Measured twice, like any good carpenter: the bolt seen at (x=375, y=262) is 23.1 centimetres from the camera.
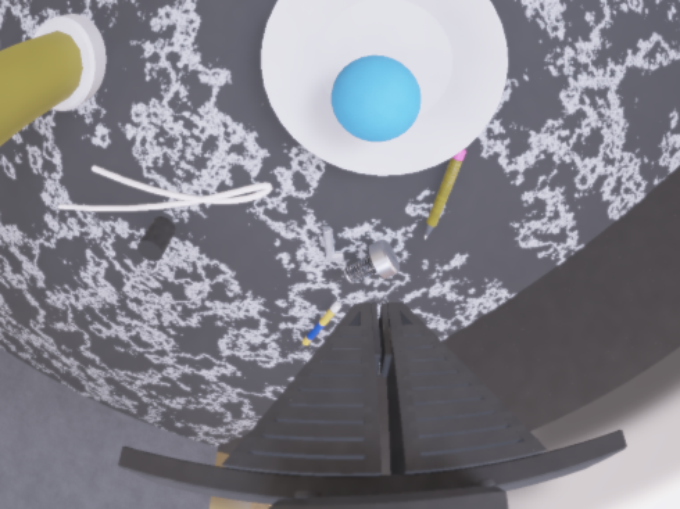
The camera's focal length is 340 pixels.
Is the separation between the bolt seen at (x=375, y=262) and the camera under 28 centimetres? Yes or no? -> Yes.
